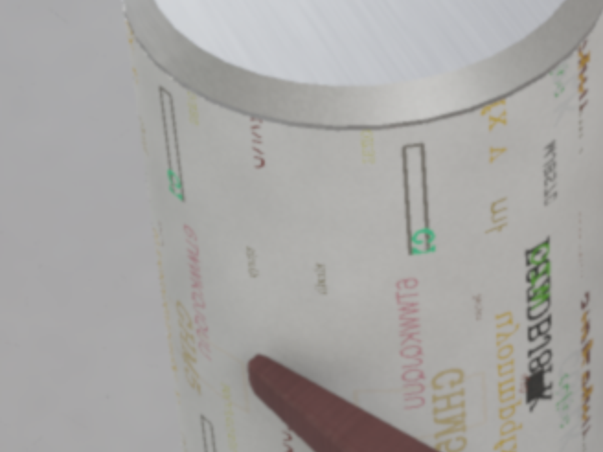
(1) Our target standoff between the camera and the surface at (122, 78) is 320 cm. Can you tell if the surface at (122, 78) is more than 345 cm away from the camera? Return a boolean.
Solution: False
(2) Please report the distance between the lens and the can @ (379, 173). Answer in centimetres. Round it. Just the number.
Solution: 45
